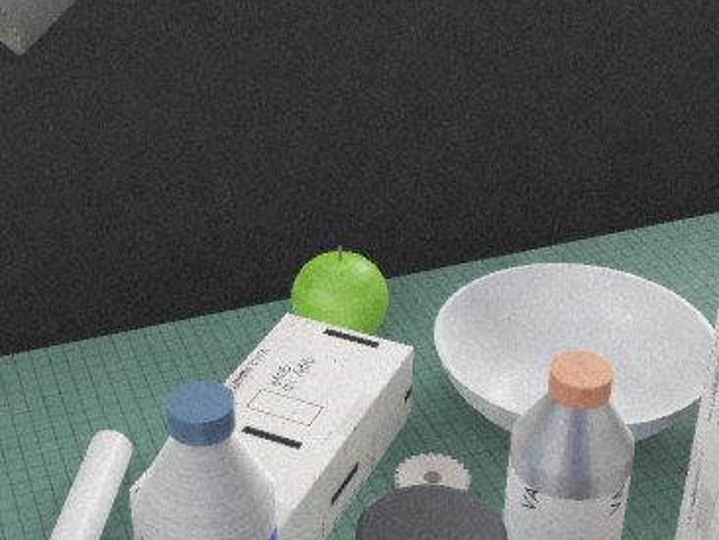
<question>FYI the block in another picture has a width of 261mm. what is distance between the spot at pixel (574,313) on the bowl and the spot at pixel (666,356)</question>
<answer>69mm</answer>
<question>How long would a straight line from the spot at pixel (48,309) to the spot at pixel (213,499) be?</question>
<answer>483mm</answer>
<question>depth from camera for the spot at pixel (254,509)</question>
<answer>608mm</answer>
